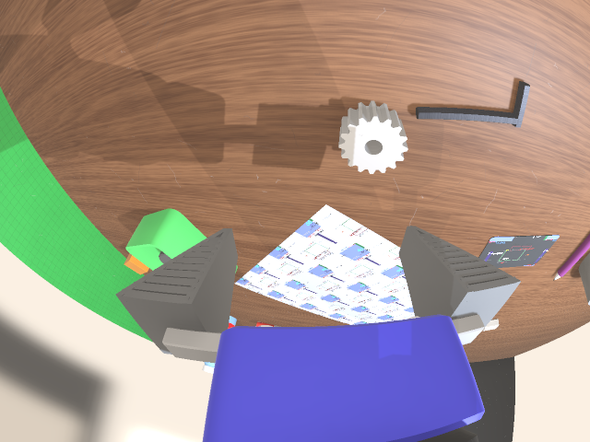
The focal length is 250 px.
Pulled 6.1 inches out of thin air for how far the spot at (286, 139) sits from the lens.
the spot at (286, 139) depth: 5.3 inches.
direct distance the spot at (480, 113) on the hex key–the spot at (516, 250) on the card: 6.1 inches.
